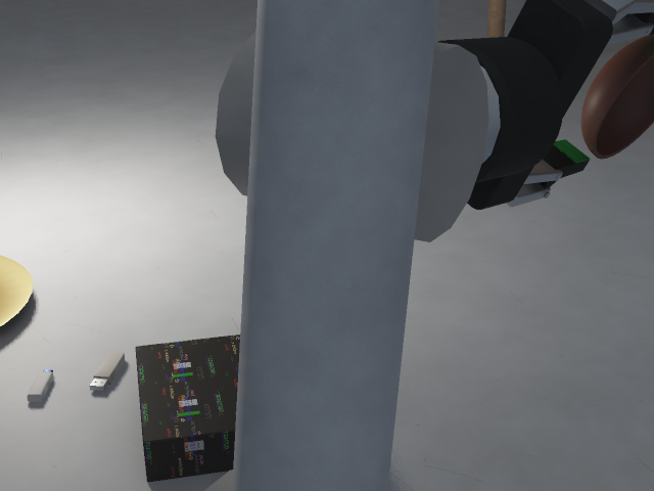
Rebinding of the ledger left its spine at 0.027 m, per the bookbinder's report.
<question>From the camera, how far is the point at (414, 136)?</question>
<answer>~0.355 m.</answer>
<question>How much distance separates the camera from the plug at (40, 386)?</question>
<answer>~0.799 m.</answer>
